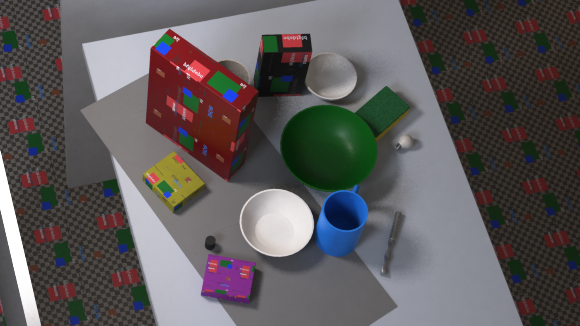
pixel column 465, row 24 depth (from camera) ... 4 metres
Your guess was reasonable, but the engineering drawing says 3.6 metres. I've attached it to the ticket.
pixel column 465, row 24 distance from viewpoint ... 3.6 metres
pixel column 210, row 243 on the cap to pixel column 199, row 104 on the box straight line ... 0.2 metres
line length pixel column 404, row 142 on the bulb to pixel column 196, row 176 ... 0.4 metres
